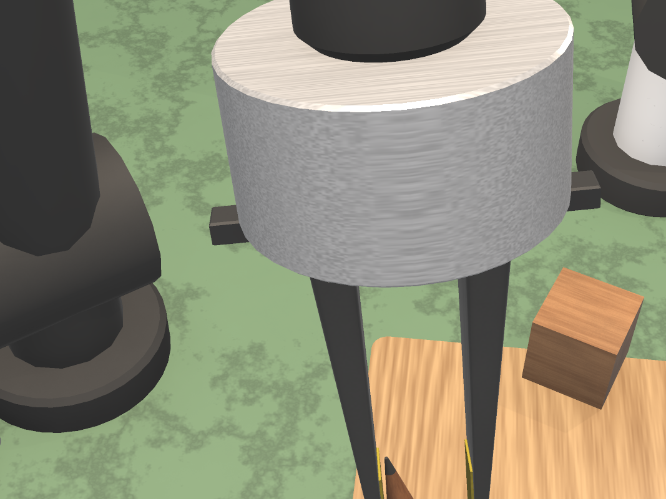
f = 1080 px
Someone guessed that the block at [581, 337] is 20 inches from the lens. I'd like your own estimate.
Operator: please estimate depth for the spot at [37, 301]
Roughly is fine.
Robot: about 25 inches
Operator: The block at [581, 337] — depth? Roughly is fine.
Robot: about 27 inches
